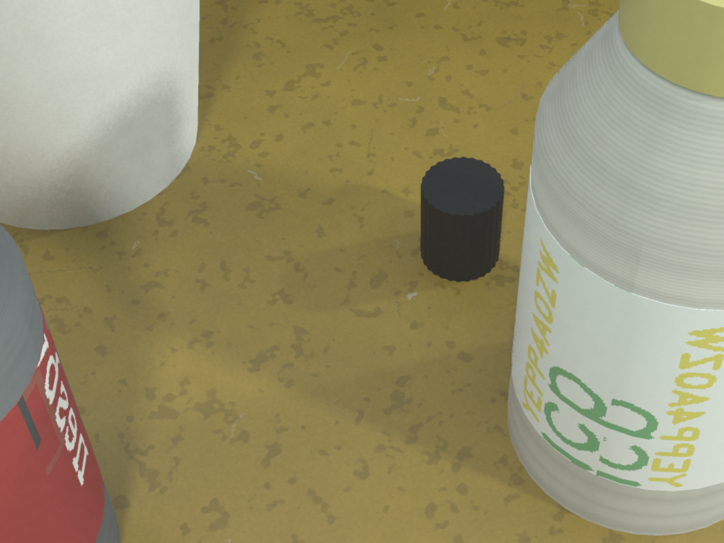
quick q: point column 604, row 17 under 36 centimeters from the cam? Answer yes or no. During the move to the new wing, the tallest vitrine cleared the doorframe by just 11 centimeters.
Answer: yes
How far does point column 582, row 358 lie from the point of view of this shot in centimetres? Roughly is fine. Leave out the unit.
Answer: 19
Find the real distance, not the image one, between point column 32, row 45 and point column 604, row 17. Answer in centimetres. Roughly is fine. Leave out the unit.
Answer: 15
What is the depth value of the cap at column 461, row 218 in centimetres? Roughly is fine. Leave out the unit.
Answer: 24
